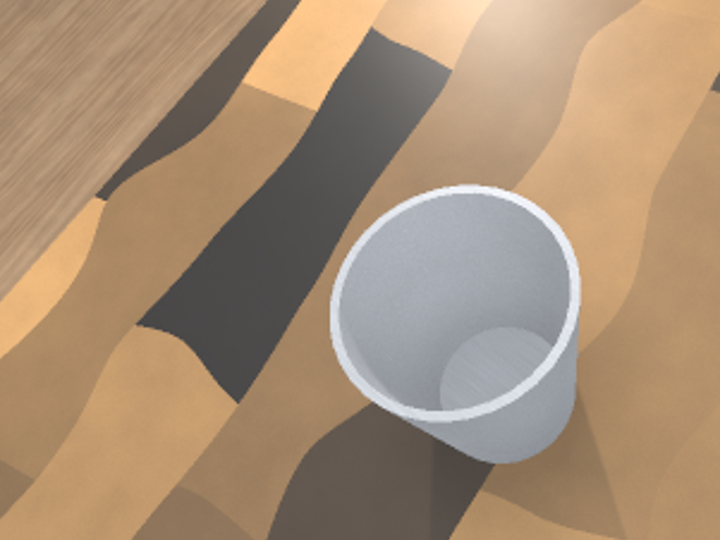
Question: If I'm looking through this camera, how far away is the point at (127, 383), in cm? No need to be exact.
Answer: 40

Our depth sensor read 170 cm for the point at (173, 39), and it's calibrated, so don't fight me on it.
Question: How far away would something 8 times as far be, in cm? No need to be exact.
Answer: 1360

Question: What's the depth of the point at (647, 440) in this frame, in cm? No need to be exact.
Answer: 31

